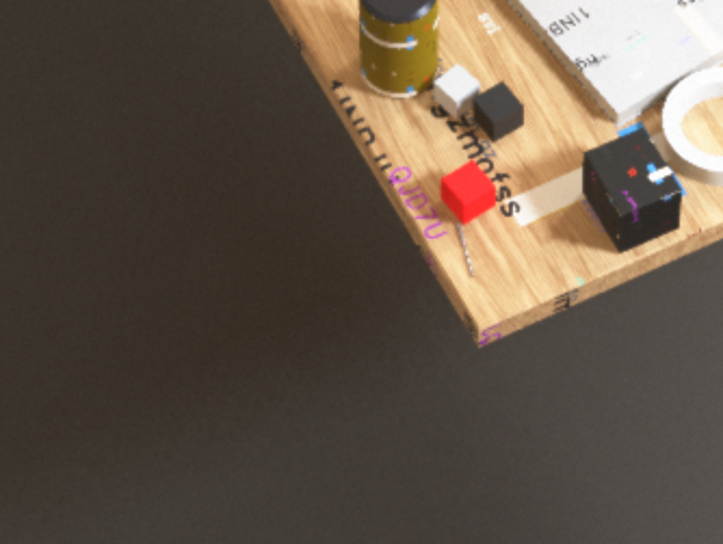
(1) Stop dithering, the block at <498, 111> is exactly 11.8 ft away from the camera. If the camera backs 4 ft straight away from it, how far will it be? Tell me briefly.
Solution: Going by the figure you gave, it's 15.8 ft.
